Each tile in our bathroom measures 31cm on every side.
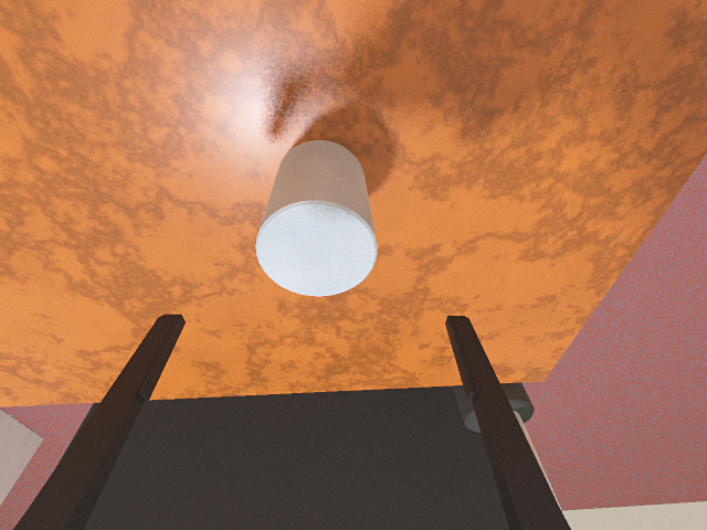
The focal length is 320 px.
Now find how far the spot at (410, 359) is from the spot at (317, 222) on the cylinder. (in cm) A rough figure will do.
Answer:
The Euclidean distance from the spot at (317, 222) on the cylinder to the spot at (410, 359) measures 26cm.
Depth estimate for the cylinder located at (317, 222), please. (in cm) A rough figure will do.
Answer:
The depth of the cylinder located at (317, 222) is 14cm.
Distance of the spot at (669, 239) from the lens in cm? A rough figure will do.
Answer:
The spot at (669, 239) sits 118cm from the camera.
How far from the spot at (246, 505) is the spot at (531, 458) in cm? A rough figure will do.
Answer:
The vector from the spot at (531, 458) to the spot at (246, 505) has a length of 57cm.
